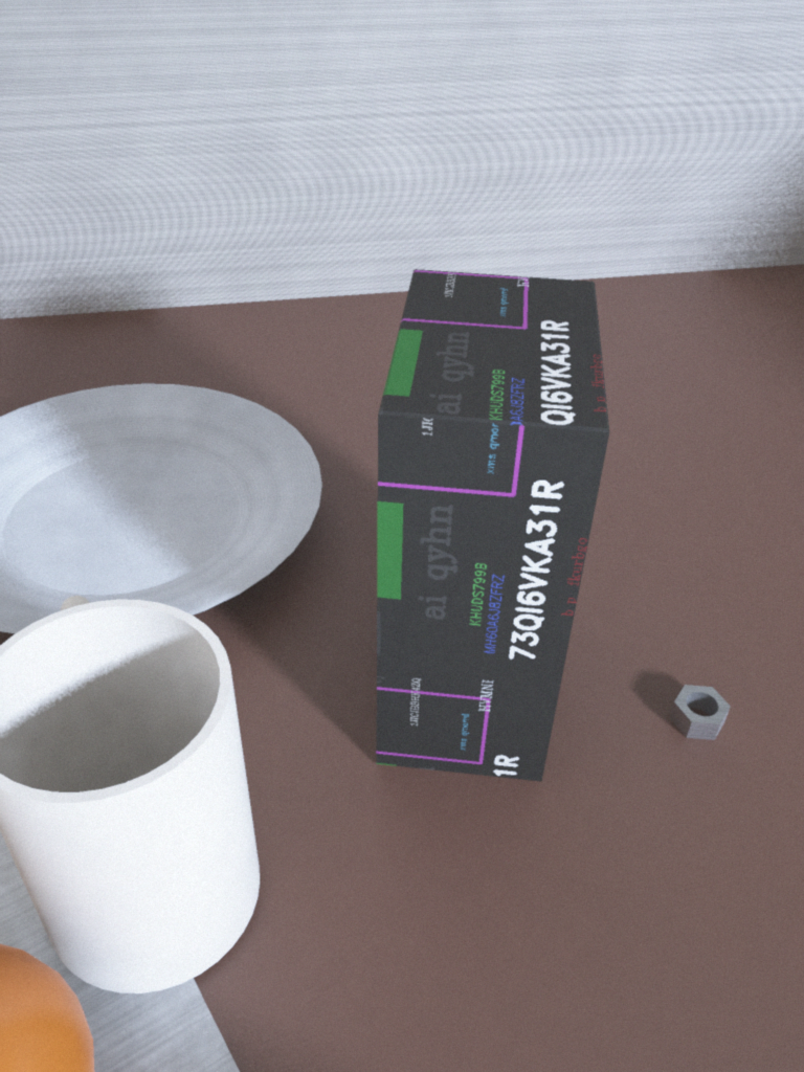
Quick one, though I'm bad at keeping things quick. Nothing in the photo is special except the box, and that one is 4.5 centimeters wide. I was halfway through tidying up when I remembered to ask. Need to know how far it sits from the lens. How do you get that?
Physical size = 4.5 cm (from the question)
Endpoints: (378, 518), (589, 532)
Size in the image = √((589 − 378)² + (532 − 518)²) = 211 px
Focal length ≈ 940 px
Distance from the camera = focal length × physical size / size in the image = 940 × 4.5 / 211 = 20.0 cm
